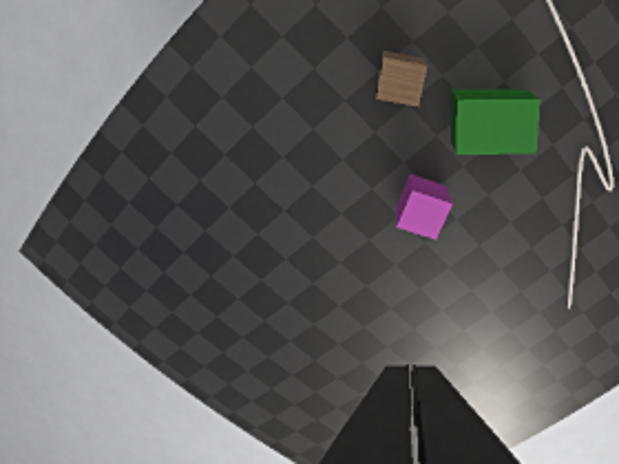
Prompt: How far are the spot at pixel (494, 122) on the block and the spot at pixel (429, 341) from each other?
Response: 24.4 cm

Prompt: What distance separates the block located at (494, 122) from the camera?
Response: 34.8 cm

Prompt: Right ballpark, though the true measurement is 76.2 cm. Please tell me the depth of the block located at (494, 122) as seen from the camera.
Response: 76.2 cm

